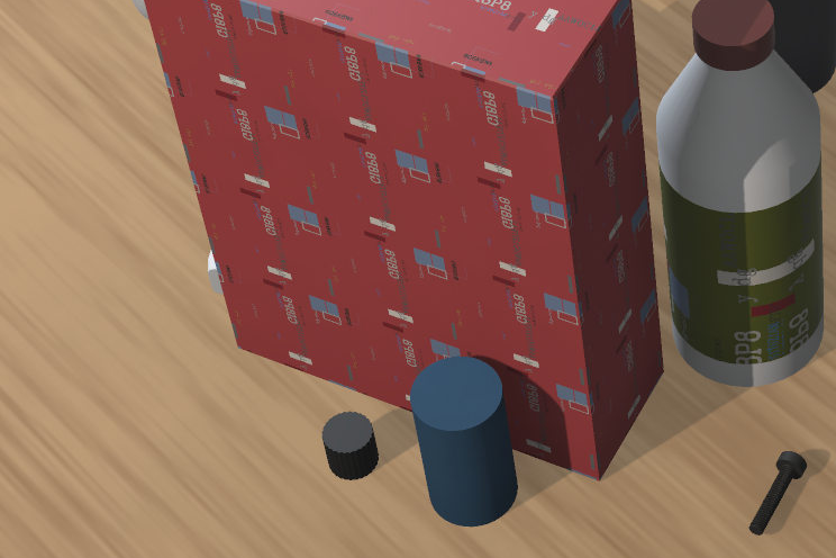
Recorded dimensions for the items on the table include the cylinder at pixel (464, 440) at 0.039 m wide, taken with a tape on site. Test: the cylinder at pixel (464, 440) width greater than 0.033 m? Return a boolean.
true

